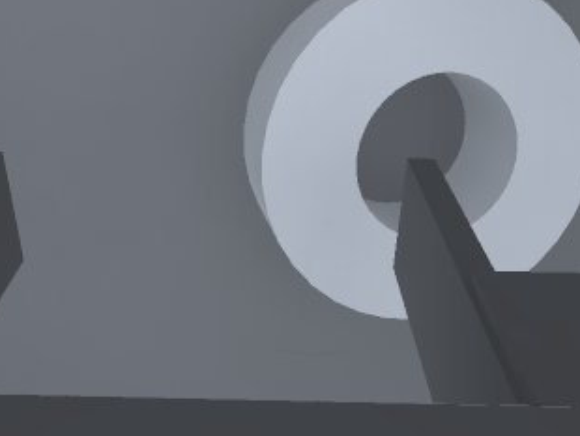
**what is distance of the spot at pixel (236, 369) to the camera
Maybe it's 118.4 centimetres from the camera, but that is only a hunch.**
14.1 centimetres

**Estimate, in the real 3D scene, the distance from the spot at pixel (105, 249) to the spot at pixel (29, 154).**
2.5 centimetres

